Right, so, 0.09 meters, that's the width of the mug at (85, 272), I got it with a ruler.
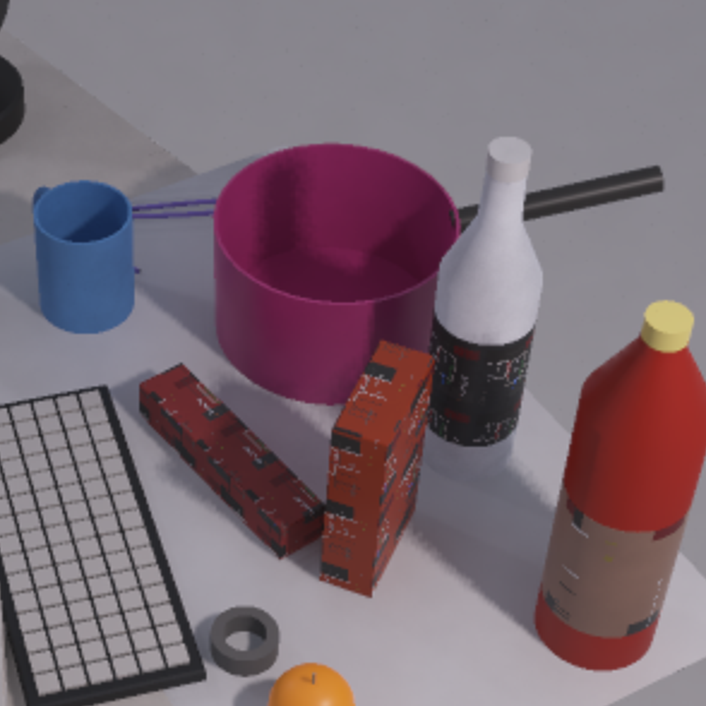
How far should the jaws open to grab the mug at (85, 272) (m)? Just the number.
0.09
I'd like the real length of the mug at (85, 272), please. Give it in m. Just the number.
0.14
